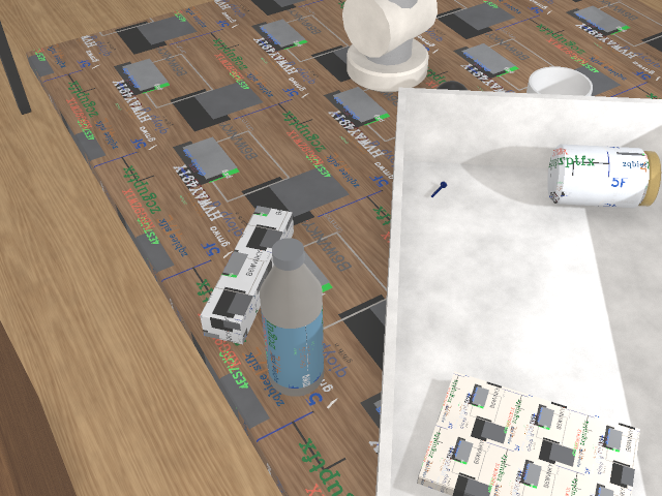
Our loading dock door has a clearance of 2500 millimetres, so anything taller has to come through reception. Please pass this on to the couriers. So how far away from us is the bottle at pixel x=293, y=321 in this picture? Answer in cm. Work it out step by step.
True span ~ 5.9 cm
Edge pixels: (262, 317), (322, 316)
Span in pixels = sqrt((322 - 262)**2 + (317 - 316)**2) = 60 px
Focal length ~ 760 px
Distance = focal length * true span / span in pixels = 760 * 5.9 / 60 = 74.7 cm
